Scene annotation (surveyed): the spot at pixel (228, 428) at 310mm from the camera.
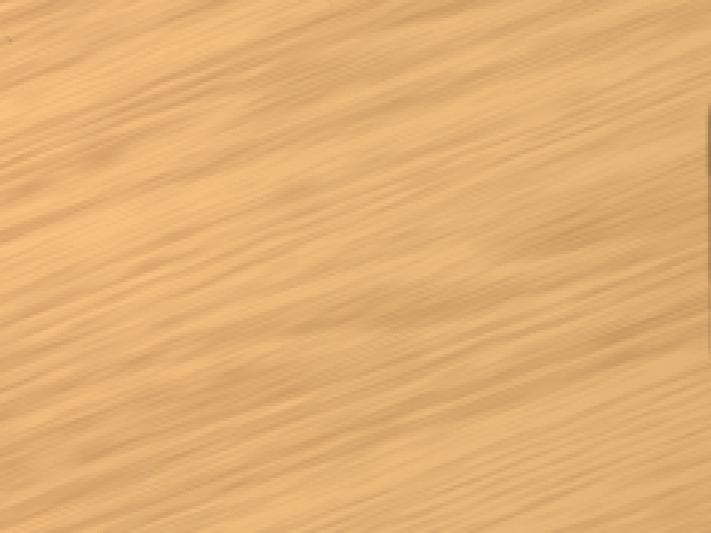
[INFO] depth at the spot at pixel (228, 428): 310mm
